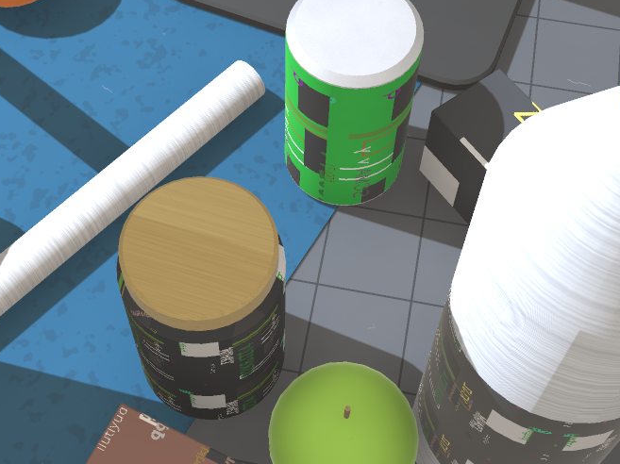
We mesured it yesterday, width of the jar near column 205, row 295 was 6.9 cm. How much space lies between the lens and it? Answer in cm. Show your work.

Actual size ≈ 6.9 cm (your figure)
Endpoints: (122, 298), (284, 298)
Size in the image = 284 - 122 = 162 px
Focal length ≈ 1130 px
Depth = focal length * actual size / size in the image = 1130 * 6.9 / 162 = 48.1 cm
